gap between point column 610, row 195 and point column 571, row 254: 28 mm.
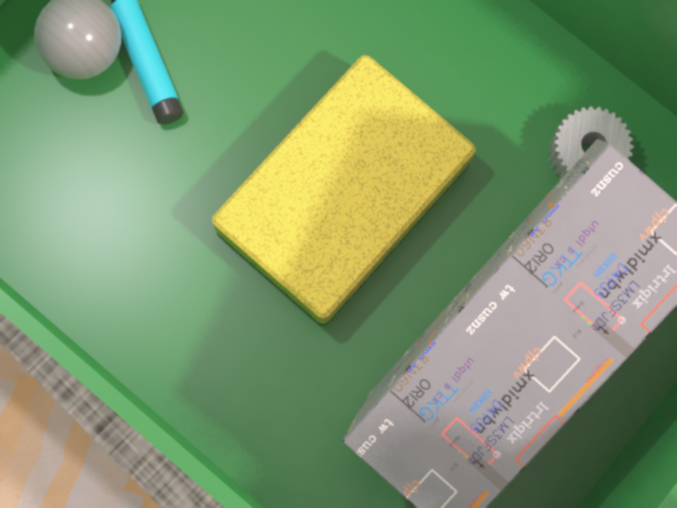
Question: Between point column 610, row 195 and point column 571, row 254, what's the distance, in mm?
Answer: 28 mm.

